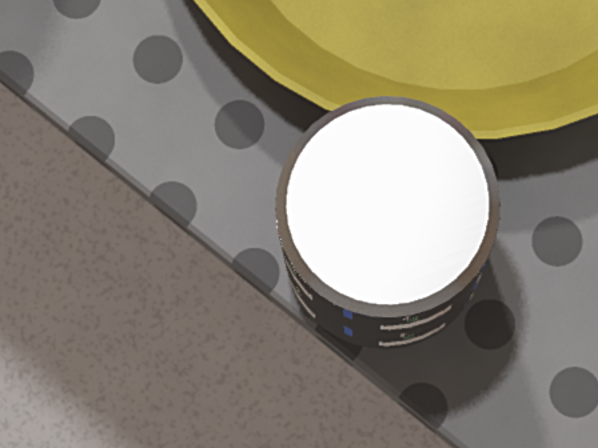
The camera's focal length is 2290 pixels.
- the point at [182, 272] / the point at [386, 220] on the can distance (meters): 0.957
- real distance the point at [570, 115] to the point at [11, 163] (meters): 0.948
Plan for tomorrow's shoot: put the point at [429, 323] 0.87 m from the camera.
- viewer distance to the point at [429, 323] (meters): 0.793
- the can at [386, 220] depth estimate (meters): 0.75
